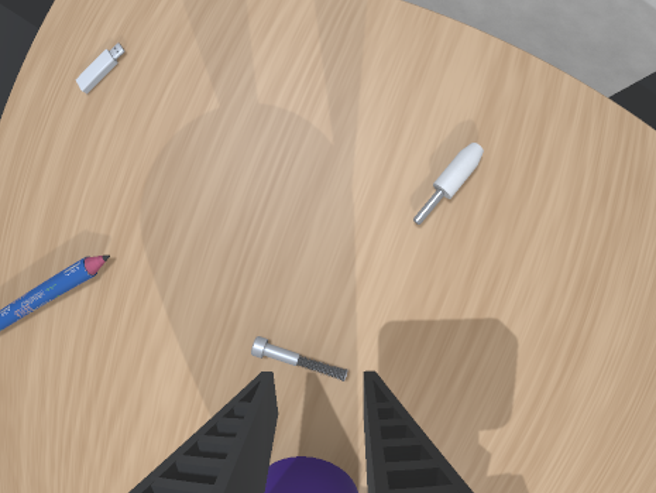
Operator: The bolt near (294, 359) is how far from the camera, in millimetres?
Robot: ~167 mm
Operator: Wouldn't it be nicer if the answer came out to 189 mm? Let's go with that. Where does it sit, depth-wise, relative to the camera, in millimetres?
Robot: ~167 mm
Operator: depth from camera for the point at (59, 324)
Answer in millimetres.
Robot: ~182 mm
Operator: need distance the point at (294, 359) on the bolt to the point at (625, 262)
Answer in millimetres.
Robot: ~175 mm
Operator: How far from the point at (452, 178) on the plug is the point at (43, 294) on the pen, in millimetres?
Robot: ~212 mm
